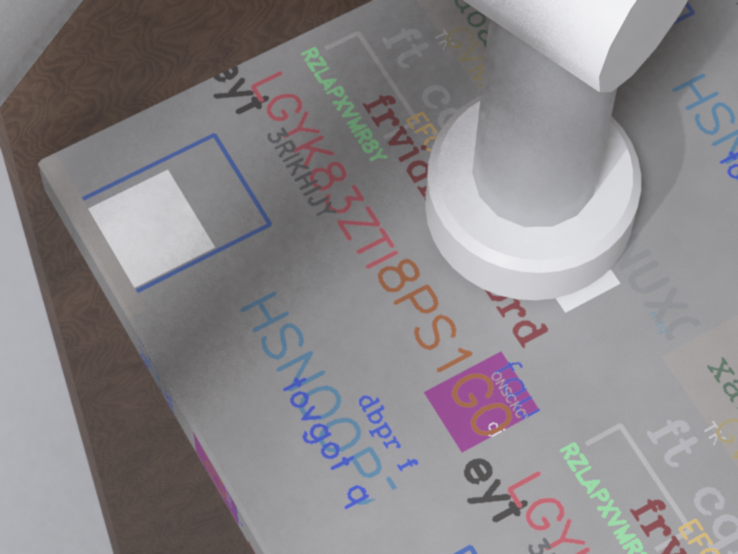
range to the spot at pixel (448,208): 95 cm.
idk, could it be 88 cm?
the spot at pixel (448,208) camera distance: 95 cm.
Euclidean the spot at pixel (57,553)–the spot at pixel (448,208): 86 cm.
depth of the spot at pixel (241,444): 94 cm.
